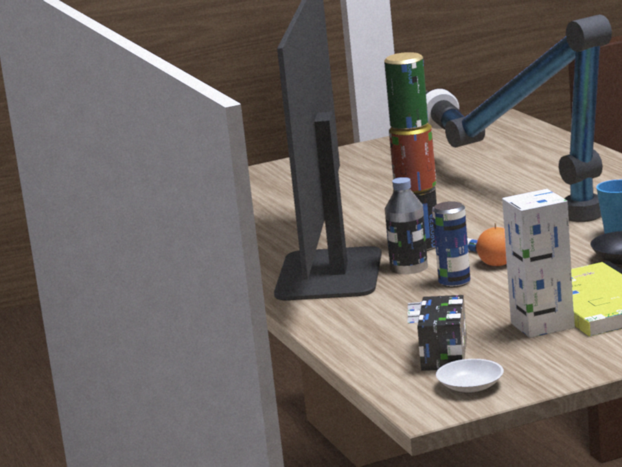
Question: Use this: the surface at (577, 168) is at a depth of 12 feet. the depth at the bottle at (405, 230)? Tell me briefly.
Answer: The depth is 11.4 feet.

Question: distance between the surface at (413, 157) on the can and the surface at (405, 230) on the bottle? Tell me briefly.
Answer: It comes to 0.5 feet.

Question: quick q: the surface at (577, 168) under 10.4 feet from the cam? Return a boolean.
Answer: false

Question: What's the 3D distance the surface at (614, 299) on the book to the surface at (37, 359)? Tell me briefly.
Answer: 11.3 feet

